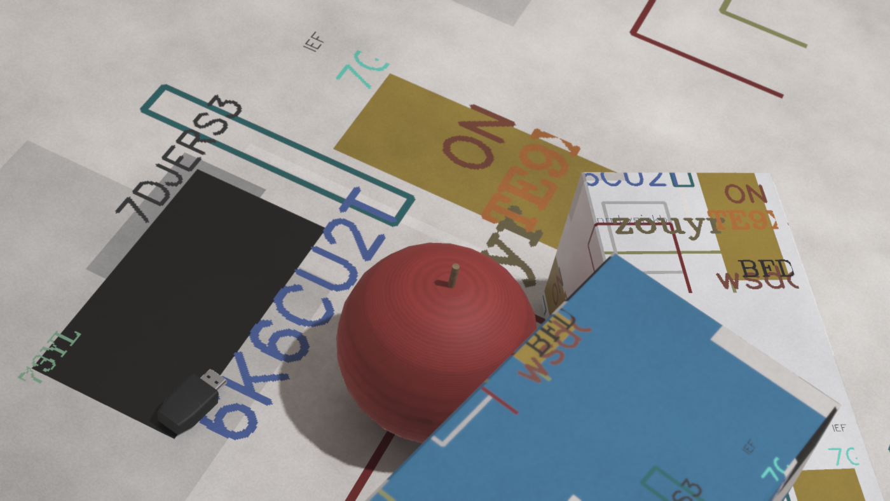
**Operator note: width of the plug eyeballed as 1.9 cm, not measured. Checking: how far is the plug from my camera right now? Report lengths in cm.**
55.2 cm.

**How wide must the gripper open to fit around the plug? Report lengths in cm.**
1.4 cm.

